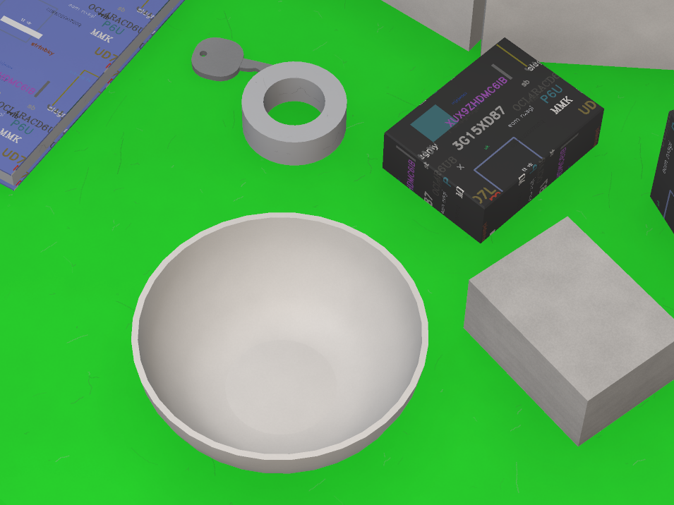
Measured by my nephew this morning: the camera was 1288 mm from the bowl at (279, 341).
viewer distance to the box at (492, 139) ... 1341 mm.
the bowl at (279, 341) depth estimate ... 1288 mm.
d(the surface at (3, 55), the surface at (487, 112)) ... 327 mm.
